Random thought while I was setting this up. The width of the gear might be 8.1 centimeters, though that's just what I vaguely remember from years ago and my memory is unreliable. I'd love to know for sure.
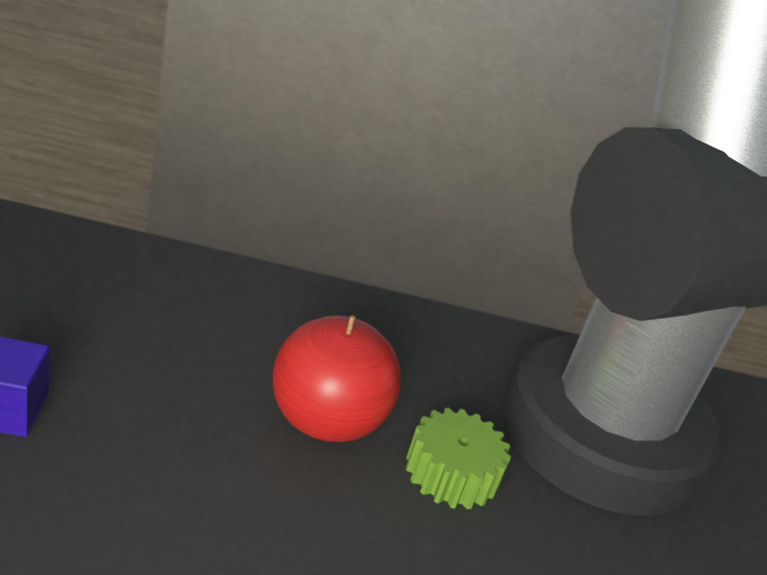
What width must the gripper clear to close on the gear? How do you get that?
Distance: about 48.3 cm
Endpoints: (411, 442), (503, 474)
Apparent size = sqrt((503 - 411)^2 + (474 - 442)^2) = 97 px
Focal length: about 930 px
True size = distance * apparent size / focal length = 48.3 * 97 / 930 = 5.0 cm
